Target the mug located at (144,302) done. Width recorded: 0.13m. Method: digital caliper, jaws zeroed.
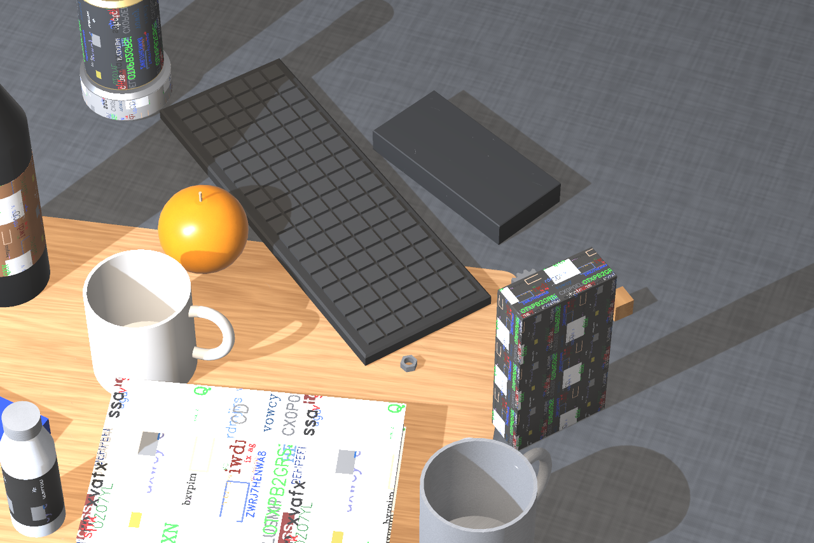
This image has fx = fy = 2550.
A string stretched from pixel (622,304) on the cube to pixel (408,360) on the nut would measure 0.24m.
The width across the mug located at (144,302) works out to 0.13m.
